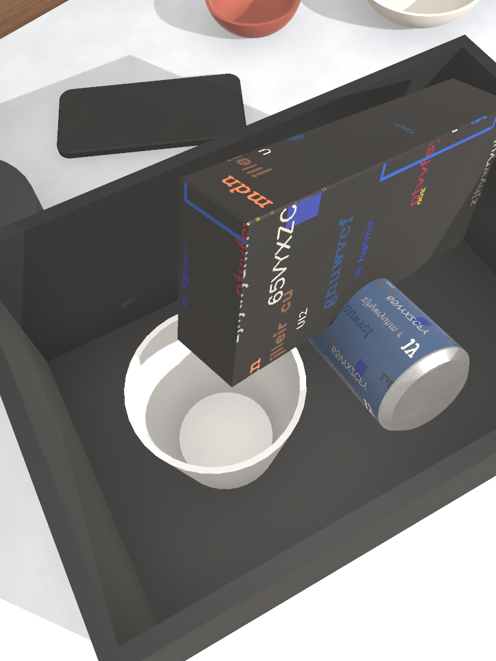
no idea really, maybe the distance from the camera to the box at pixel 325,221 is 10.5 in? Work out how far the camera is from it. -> about 9.8 in
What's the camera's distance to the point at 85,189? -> about 18.2 in
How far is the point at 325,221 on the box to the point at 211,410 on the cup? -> about 6.3 in
